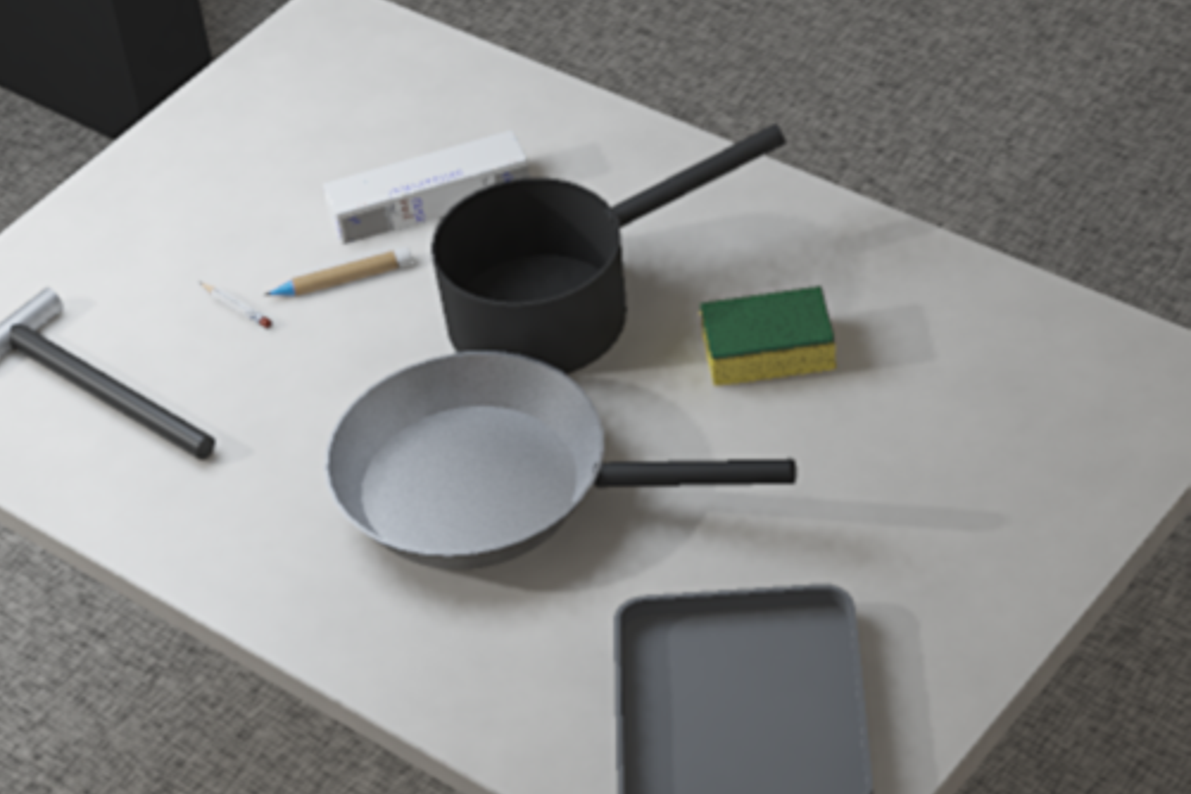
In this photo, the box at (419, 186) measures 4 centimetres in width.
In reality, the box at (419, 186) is 4 centimetres wide.
